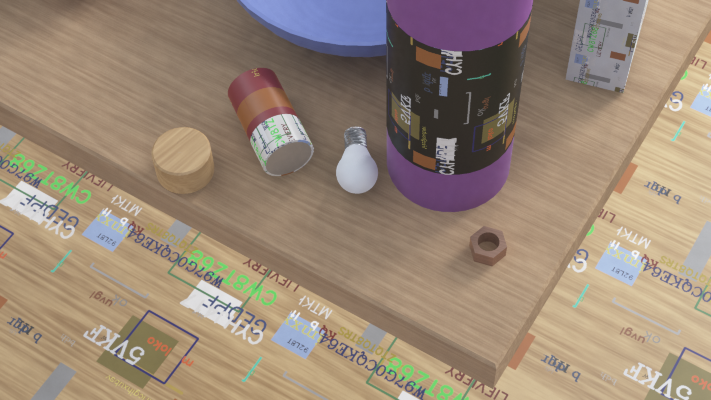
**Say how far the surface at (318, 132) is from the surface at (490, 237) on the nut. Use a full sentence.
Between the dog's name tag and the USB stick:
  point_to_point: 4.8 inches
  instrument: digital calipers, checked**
Going straight from the surface at (490, 237) on the nut to the surface at (318, 132) covers 5.1 inches.

